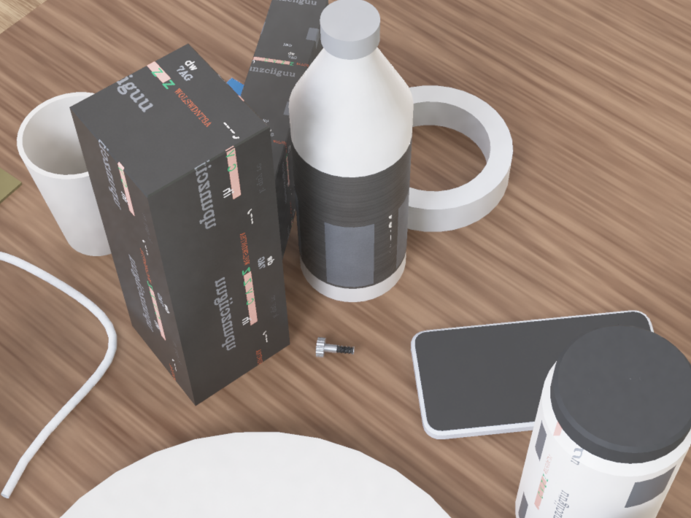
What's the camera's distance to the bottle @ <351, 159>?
It's 0.662 m away.
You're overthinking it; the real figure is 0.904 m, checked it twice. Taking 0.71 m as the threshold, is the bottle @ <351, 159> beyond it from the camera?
Yes.
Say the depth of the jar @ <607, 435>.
0.759 m.
